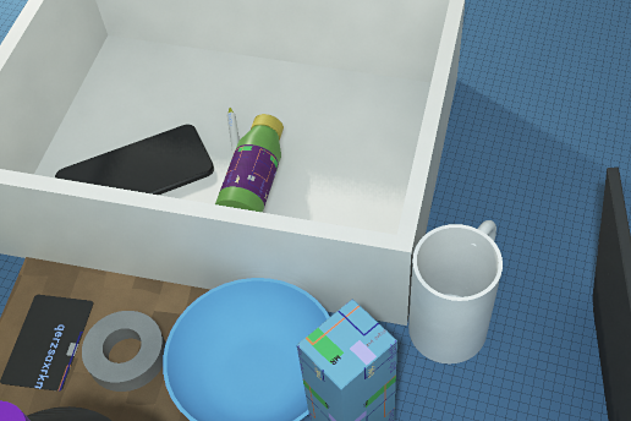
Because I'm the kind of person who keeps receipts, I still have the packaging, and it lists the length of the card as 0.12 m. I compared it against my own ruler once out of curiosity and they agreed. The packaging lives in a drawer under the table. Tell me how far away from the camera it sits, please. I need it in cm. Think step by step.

Physical span = 12.0 cm (as stated)
Edge pixels: (30, 387), (63, 297)
Apparent span = √((63 - 30)² + (387 - 297)²) = 96 px
Focal length ≈ 850 px
Distance = focal length × physical span / apparent span = 850 × 12.0 / 96 = 106.2 cm
